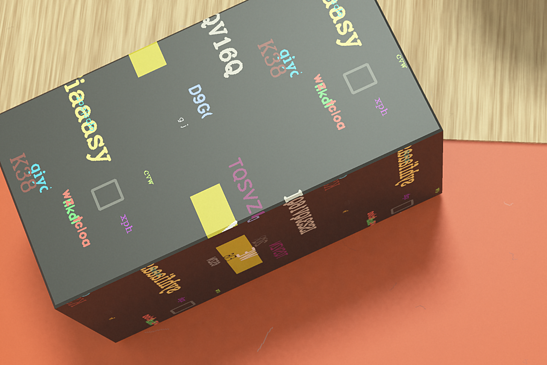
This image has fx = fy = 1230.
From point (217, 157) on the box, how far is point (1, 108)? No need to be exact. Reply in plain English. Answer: It's about 13 centimeters.
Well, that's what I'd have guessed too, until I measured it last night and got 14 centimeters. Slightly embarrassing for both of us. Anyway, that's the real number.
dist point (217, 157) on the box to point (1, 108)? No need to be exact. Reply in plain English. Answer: According to the information above, 14 centimeters.
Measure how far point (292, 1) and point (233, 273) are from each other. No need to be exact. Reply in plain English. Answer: It comes to 10 centimeters.
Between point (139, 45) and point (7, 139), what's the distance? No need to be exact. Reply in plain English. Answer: It comes to 11 centimeters.
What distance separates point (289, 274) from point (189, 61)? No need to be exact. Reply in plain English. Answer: Straight line: 10 centimeters.
